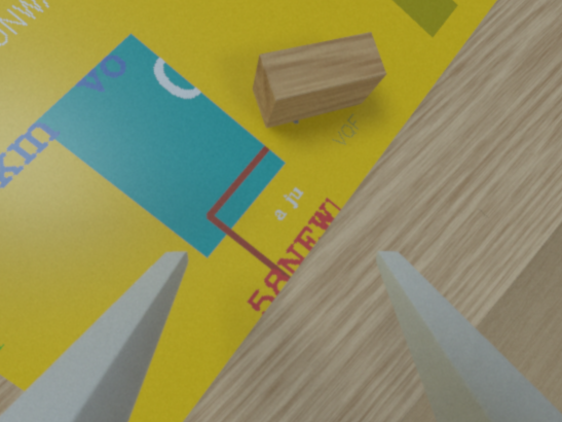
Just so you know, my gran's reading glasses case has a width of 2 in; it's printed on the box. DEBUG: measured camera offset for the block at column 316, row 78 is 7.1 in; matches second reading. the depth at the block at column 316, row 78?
7.1 in
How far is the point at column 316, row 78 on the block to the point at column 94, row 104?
4.8 in
